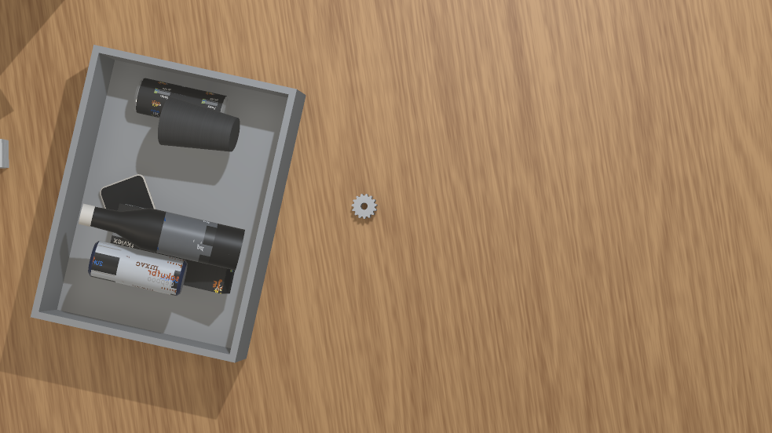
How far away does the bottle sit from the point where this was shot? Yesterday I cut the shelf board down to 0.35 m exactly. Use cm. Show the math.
Real size ≈ 23.0 cm
Edge pixels: (81, 213), (240, 250)
Apparent size = √((240 - 81)² + (250 - 213)²) = 163 px
Focal length ≈ 2160 px
Distance = focal length · real size / apparent size = 2160 · 23.0 / 163 = 304.8 cm
